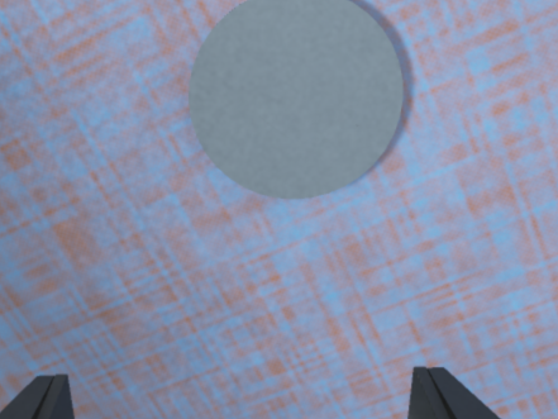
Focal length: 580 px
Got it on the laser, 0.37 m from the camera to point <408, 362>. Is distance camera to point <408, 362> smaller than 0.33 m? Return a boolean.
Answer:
False
